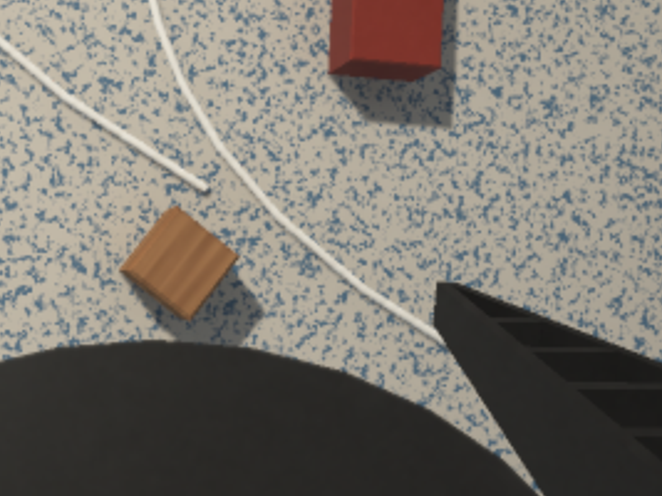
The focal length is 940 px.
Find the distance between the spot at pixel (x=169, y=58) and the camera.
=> 12.1 in
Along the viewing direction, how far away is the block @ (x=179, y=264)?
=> 11.2 in
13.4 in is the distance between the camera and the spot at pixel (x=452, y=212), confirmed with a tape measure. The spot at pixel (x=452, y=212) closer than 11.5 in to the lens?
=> No
